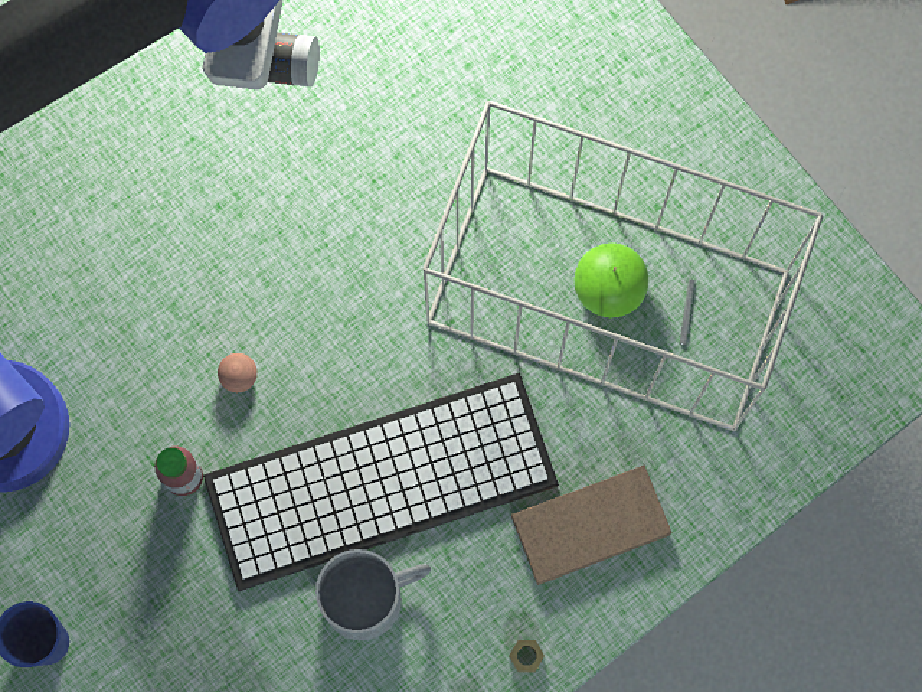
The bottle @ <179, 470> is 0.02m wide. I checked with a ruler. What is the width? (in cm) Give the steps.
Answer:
True size = 2.0 cm, as given
No estimate is needed, so the answer is 2.0 cm.
